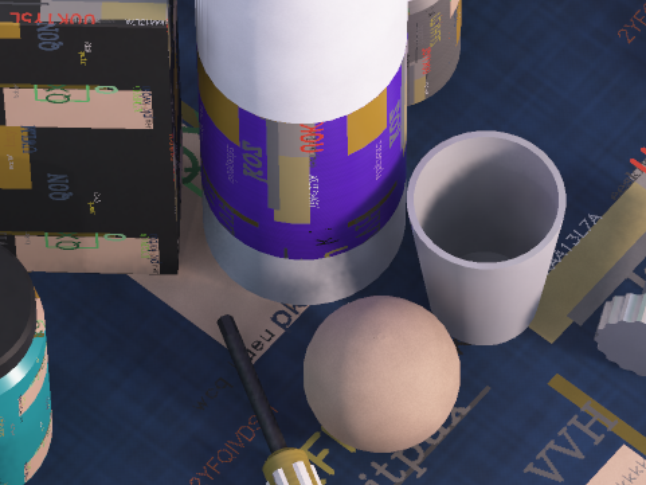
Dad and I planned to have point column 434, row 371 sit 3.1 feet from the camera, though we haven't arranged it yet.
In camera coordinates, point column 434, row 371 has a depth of 11.1 feet.
